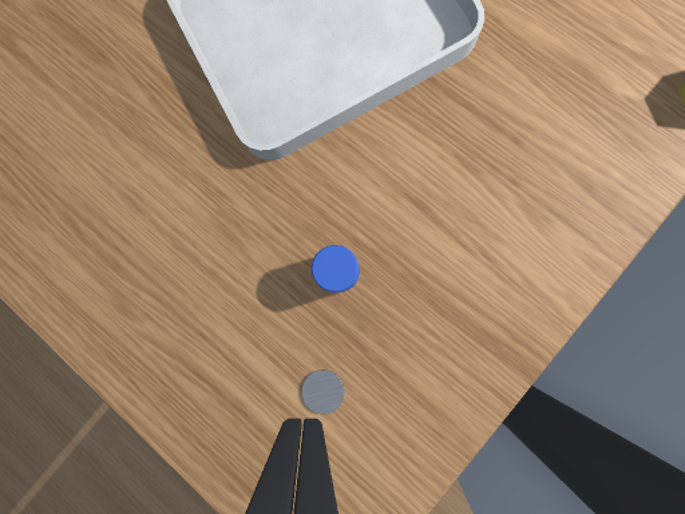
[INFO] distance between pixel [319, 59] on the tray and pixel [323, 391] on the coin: 21cm
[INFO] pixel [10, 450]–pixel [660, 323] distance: 165cm
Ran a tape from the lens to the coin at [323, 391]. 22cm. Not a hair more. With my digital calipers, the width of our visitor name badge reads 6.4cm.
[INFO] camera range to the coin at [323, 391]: 22cm
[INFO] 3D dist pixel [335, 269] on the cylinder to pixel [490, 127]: 13cm
